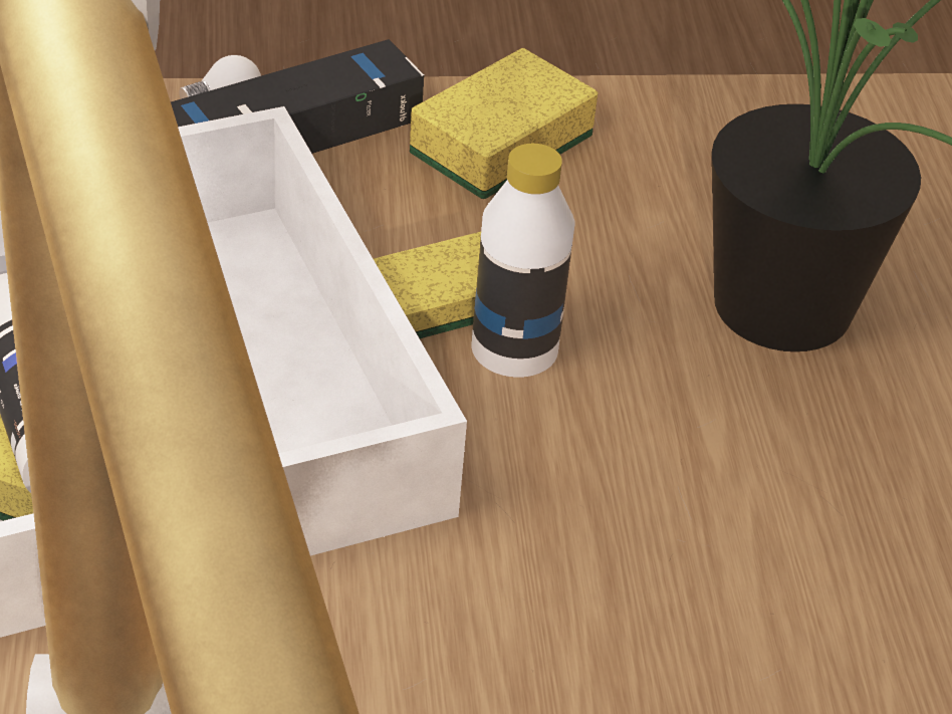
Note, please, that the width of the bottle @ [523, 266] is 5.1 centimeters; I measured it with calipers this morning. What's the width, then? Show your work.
Actual span = 5.1 cm (as stated)
There's nothing to calculate: the width is 5.1 cm.
